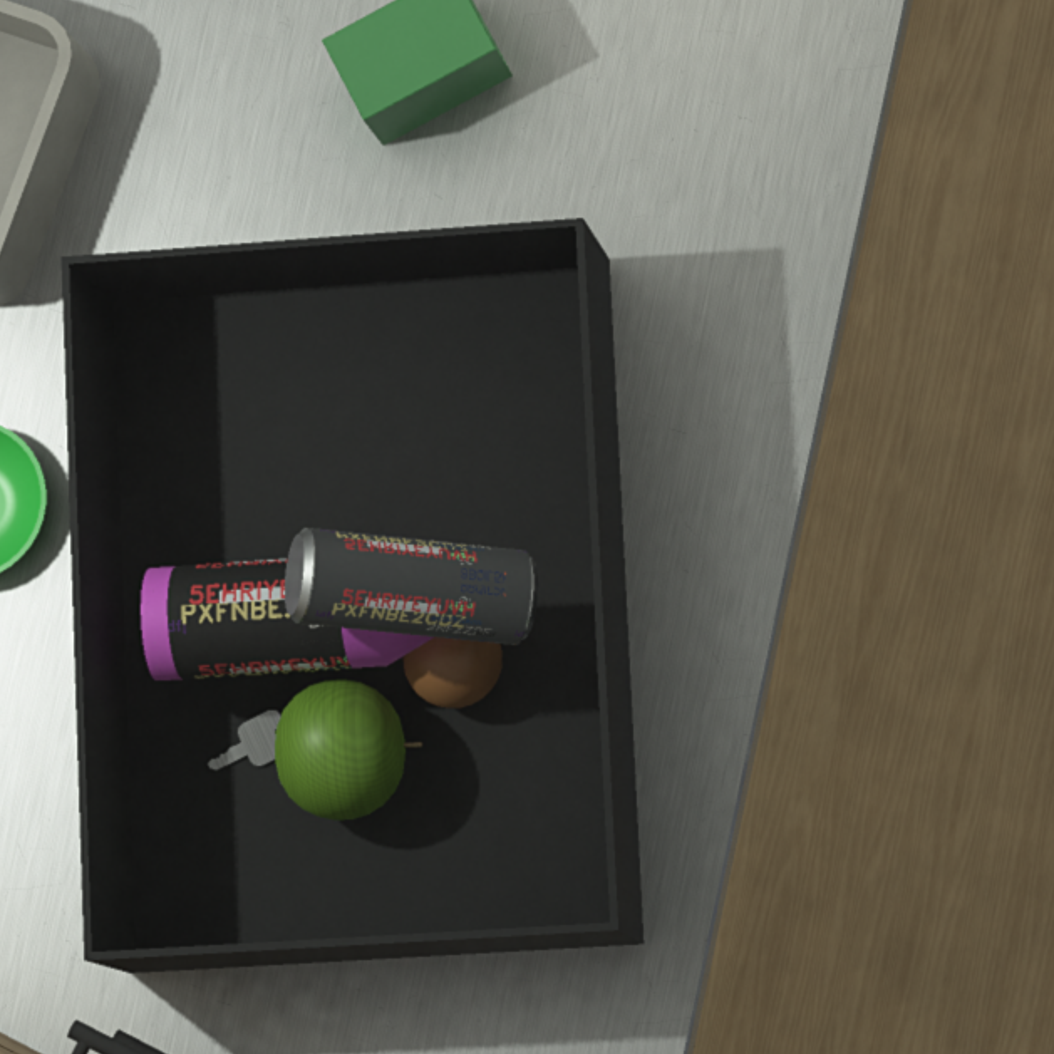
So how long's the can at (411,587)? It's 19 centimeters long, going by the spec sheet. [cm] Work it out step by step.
Actual size = 19.0 cm, as given
No estimate is needed, so the answer is 19.0 cm.
